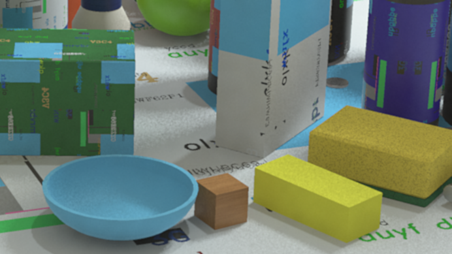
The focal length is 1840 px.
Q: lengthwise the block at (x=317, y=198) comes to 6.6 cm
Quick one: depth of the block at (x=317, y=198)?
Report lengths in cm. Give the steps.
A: Actual span ≈ 6.6 cm (from the question)
Edge pixels: (254, 172), (379, 224)
Apparent span = √((379 - 254)² + (224 - 172)²) = 135 px
Distance = focal length · actual span / apparent span = 1840 · 6.6 / 135 = 90.0 cm
